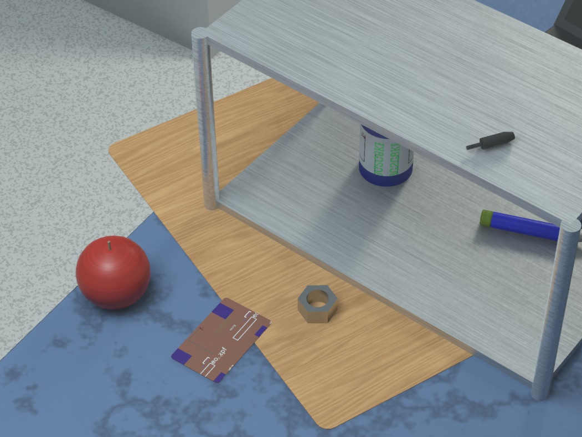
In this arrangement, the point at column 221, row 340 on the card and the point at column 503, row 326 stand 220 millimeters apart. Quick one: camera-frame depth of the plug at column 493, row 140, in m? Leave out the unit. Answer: 1.05
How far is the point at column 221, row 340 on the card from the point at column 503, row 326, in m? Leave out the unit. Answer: 0.22
